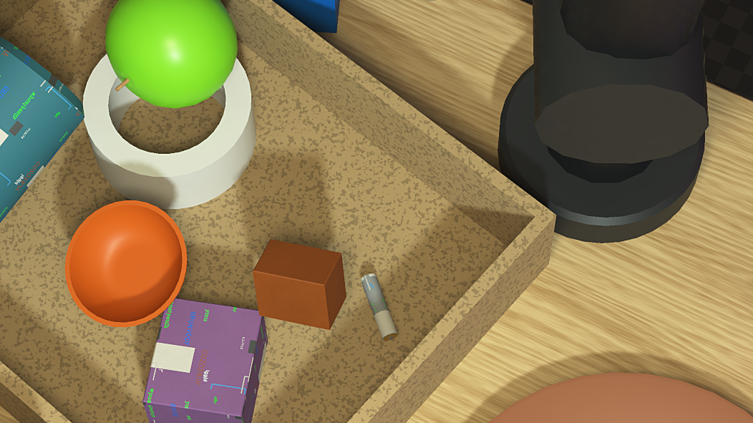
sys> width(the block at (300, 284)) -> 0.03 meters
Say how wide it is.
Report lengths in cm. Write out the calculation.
Real size = 3.0 cm (your figure)
So the width is 3.0 cm.
